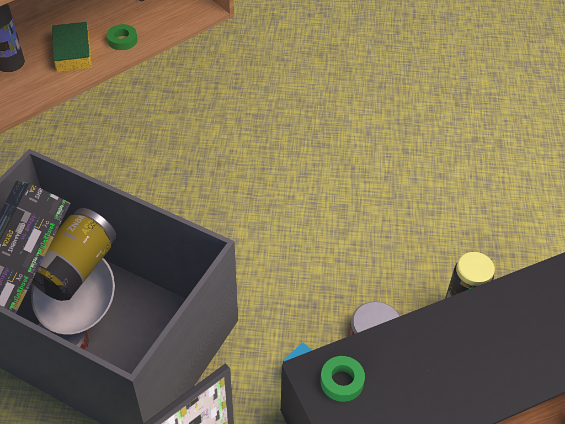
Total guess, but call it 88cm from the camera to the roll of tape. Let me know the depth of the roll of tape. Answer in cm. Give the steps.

Physical size ≈ 6.0 cm
Edge pixels: (320, 378), (364, 378)
Size in the image = 364 - 320 = 44 px
Focal length ≈ 840 px
Depth = focal length * physical size / size in the image = 840 * 6.0 / 44 = 114.5 cm
